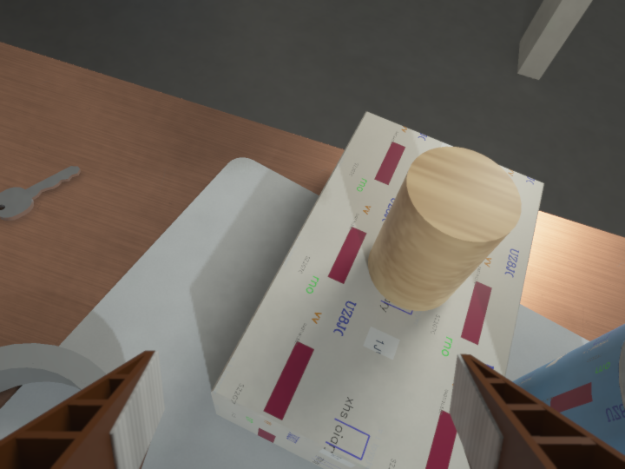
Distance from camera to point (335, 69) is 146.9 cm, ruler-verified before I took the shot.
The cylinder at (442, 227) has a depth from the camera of 15.9 cm.
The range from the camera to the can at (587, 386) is 15.5 cm.
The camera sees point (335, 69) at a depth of 146.9 cm.
